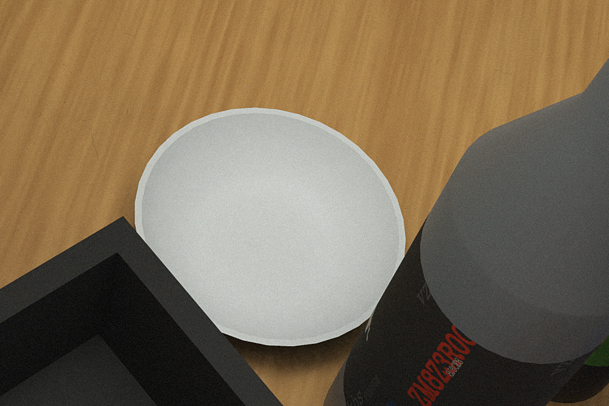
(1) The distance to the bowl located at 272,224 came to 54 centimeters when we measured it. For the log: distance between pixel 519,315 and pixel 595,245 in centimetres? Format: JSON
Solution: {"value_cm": 3.1}
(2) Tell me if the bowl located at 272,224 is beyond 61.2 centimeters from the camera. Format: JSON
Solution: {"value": false}
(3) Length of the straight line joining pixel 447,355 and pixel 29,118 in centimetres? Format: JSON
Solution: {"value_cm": 21.4}
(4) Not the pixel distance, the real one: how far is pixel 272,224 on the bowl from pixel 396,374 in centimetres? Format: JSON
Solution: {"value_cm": 12.2}
